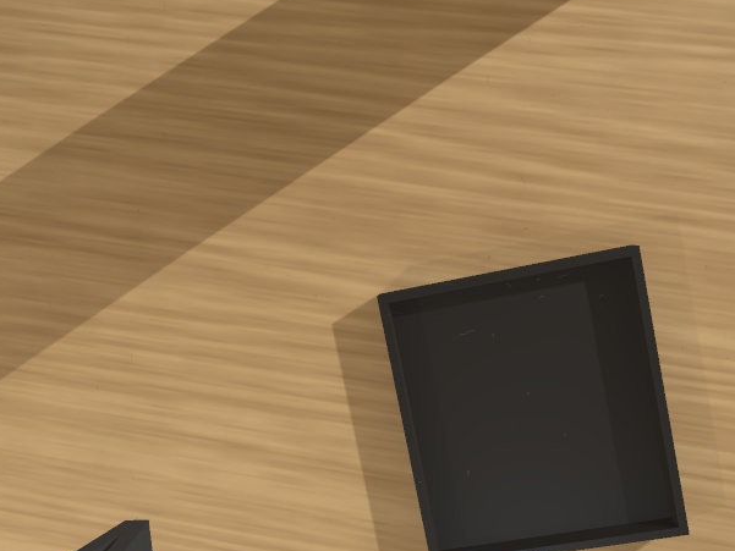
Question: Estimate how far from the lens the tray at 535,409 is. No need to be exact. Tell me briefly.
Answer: About 38 cm from the camera.

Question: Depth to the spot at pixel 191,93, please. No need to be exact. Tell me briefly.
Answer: Depth: 40 cm.

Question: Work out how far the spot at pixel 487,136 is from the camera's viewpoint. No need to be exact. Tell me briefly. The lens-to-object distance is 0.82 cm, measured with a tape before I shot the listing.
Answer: Roughly 38 cm. The 0.82 cm figure must have the wrong number or unit.

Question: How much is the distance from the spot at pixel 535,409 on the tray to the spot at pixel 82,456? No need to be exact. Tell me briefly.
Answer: 30 cm

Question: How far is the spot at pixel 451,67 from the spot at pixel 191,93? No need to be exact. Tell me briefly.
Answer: Around 16 cm, point to point.

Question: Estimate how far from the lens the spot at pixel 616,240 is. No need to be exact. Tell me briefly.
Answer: Somewhere near 37 cm.

